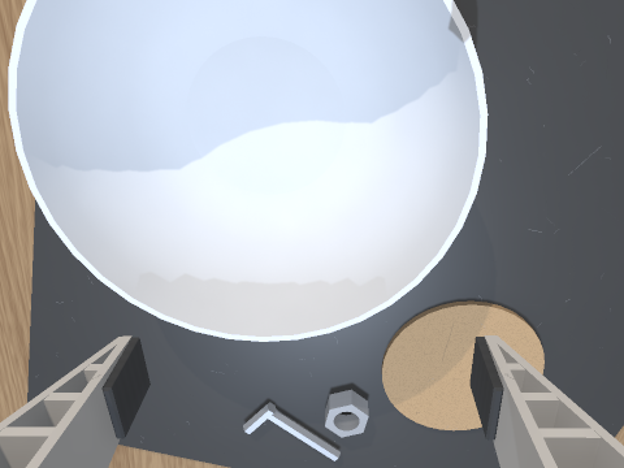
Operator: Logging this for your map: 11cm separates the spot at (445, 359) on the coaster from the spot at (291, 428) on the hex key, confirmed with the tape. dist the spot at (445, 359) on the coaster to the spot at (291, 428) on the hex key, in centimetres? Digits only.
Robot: 11
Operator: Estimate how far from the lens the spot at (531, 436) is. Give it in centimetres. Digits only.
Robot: 8.6
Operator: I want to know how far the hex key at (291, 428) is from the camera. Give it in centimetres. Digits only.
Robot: 34
